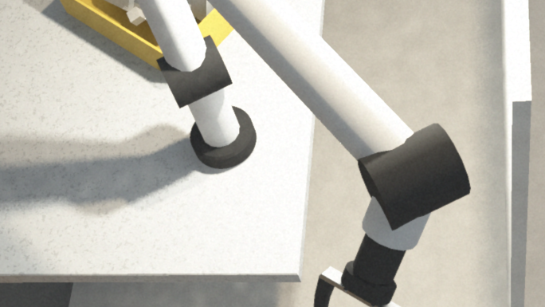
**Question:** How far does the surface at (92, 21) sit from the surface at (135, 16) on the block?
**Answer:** Straight-line distance, the surface at (135, 16) on the block to the surface at (92, 21): 111mm.

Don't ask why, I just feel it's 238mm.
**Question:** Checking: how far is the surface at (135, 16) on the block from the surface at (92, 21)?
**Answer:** The segment joining the surface at (135, 16) on the block and the surface at (92, 21) has a length of 111mm.

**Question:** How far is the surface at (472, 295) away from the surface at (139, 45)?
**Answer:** The surface at (472, 295) and the surface at (139, 45) are 969mm apart.

